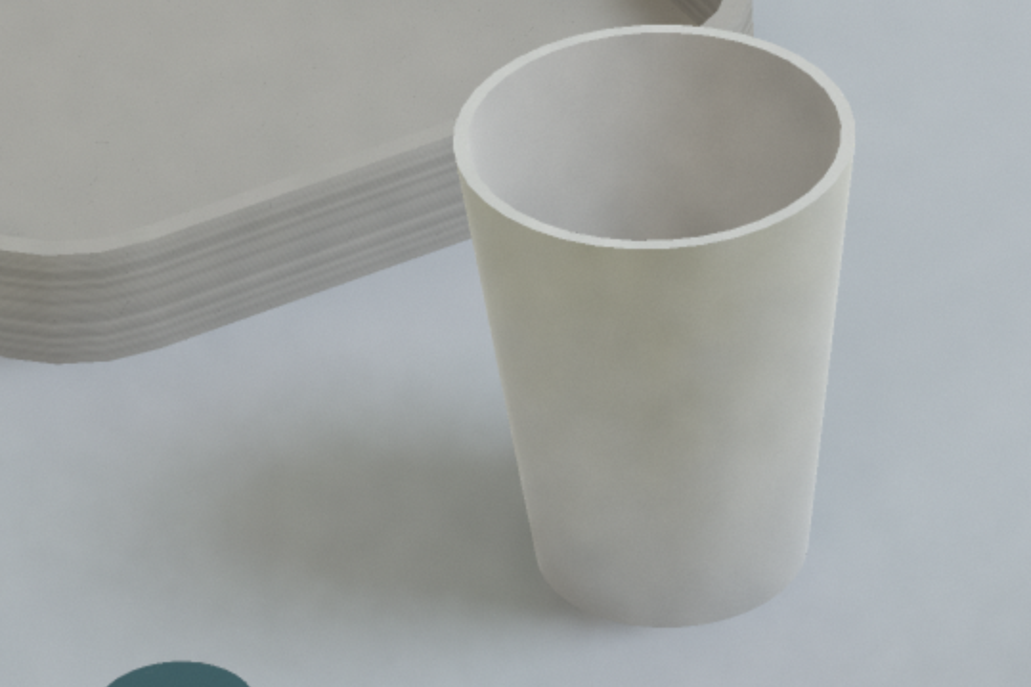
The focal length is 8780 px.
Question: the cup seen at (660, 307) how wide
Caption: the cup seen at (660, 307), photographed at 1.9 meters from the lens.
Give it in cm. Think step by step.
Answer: Depth ≈ 190.0 cm (from the question)
Opposite edges: (495, 358), (836, 290)
Size in the image = √((836 - 495)² + (358 - 290)²) = 348 px
True size = depth · size in the image / focal length = 190.0 · 348 / 8780 = 7.5 cm
